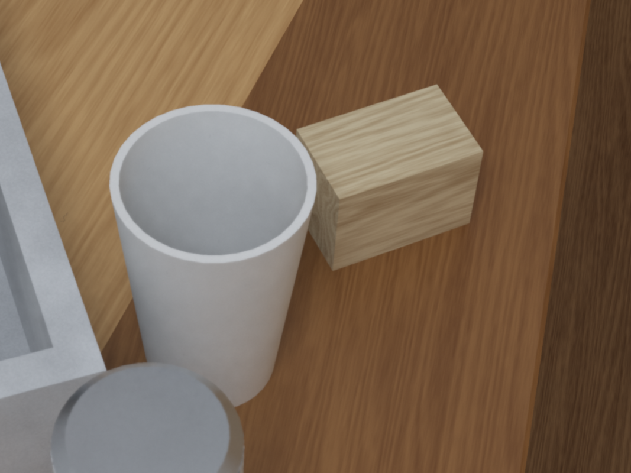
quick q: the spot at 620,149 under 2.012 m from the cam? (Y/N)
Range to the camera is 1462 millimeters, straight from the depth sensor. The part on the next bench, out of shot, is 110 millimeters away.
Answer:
Y
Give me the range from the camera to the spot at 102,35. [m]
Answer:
0.576 m
